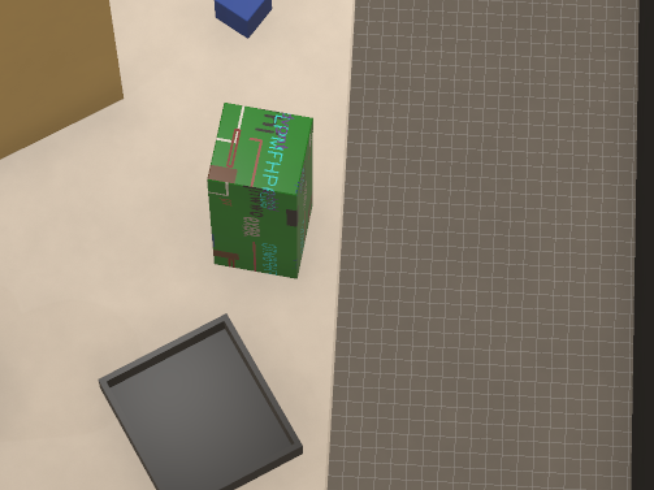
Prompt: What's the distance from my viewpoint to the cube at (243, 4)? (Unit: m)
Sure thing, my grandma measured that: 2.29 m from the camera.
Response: 2.29 m

